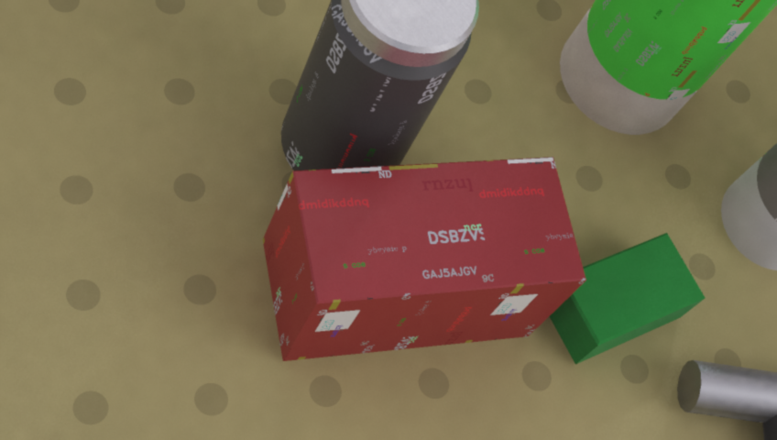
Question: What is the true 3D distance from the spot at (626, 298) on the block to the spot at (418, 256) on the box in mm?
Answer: I'd say 132 millimetres.

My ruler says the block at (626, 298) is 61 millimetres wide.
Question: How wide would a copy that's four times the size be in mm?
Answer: That would be 244 millimetres.

